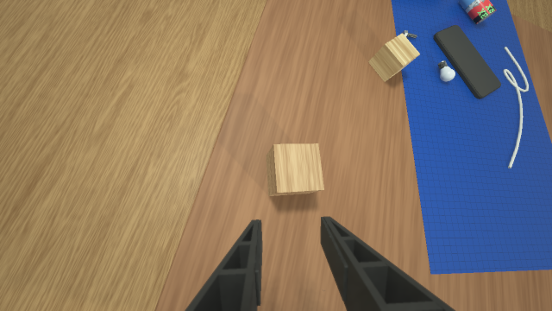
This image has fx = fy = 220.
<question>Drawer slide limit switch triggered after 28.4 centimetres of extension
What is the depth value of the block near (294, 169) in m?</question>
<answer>The depth is 0.234 metres.</answer>
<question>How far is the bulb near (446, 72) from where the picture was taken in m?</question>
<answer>0.37 metres.</answer>
